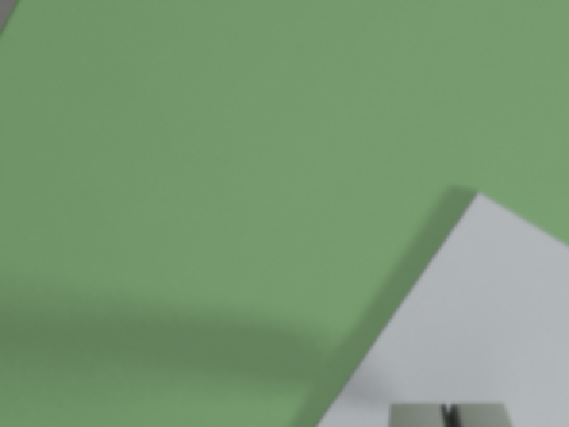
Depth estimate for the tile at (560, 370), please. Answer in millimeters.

~118 mm

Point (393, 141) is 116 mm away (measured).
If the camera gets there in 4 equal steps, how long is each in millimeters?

29 mm

